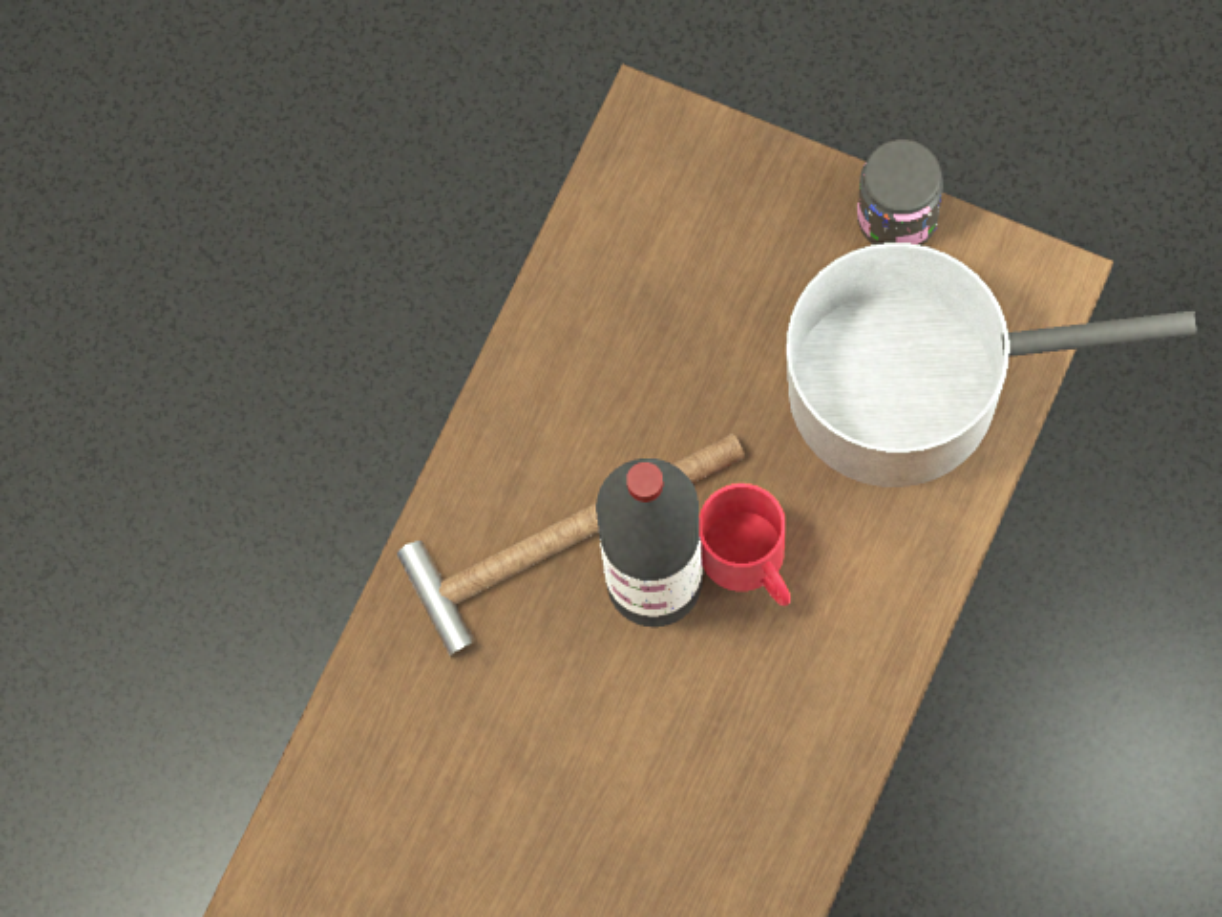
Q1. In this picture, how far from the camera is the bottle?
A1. 2.85 metres

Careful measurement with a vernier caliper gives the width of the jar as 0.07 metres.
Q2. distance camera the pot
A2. 3 metres

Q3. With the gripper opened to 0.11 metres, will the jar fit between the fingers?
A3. yes

